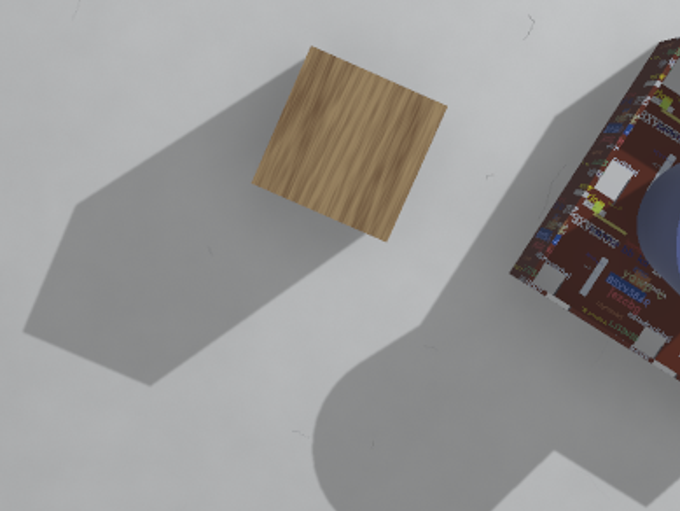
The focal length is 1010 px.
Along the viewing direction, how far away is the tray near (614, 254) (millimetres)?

468 mm.

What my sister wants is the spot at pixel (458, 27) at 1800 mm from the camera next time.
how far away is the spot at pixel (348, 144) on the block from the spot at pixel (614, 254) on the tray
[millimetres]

146 mm.

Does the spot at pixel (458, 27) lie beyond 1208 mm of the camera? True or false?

False.

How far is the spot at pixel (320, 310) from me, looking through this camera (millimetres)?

466 mm.

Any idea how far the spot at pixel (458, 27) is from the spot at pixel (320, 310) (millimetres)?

143 mm.

